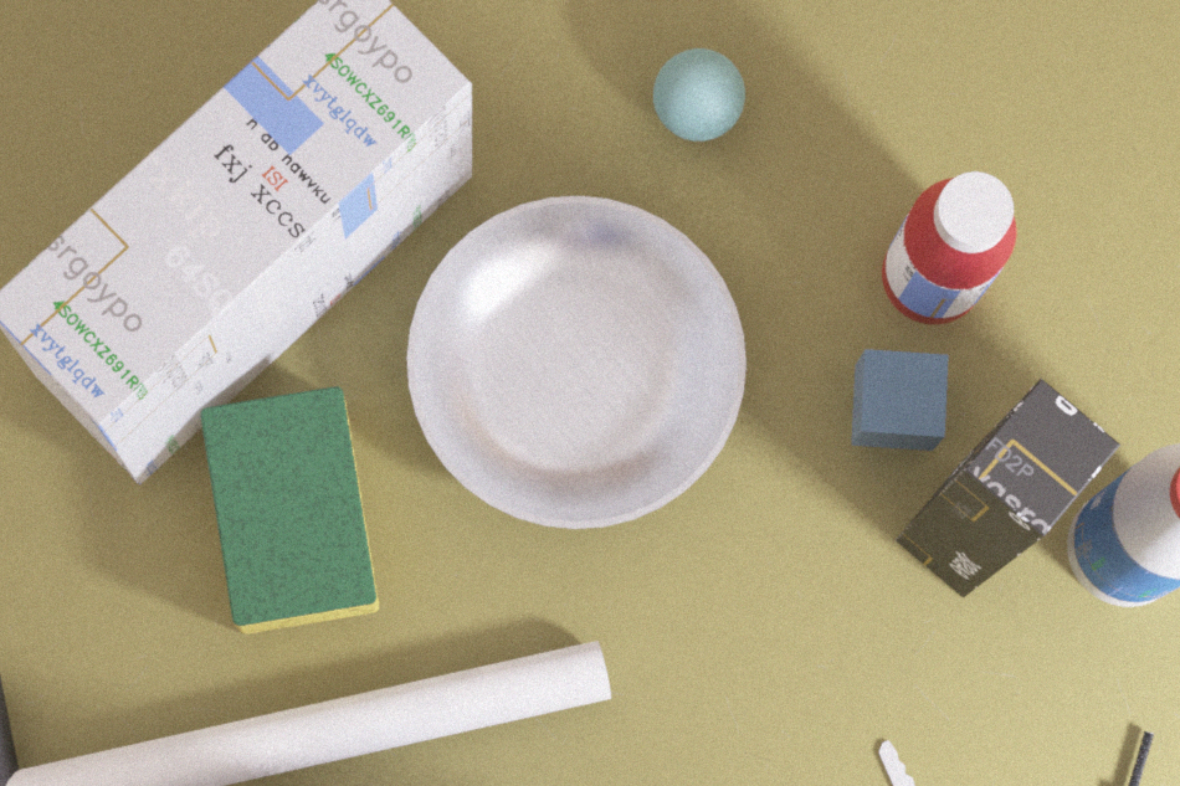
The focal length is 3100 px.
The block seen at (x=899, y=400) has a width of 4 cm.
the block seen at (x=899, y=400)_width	4 cm
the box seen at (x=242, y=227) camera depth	124 cm
